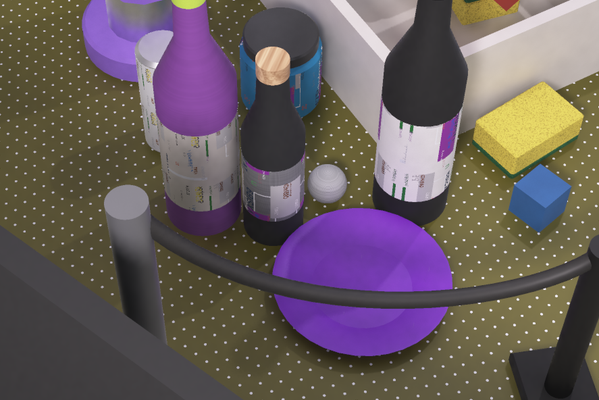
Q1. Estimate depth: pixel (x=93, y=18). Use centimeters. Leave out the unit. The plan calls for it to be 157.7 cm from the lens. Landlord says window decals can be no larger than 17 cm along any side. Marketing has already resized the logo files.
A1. 142.3

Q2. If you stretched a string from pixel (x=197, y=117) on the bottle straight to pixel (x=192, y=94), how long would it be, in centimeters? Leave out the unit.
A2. 2.4

